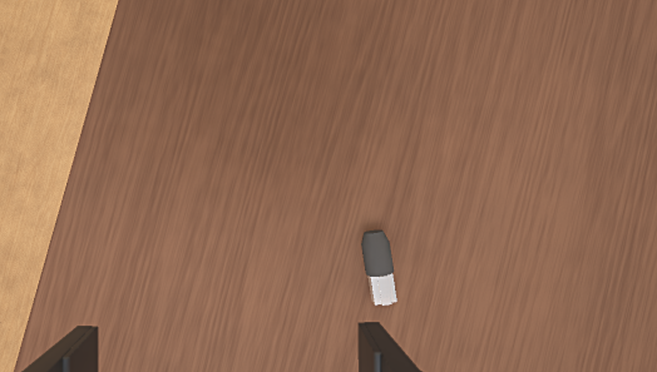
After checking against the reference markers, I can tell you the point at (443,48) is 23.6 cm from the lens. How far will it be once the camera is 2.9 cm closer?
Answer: 20.7 cm
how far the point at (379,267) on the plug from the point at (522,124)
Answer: 11.2 cm
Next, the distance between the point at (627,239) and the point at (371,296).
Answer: 14.4 cm
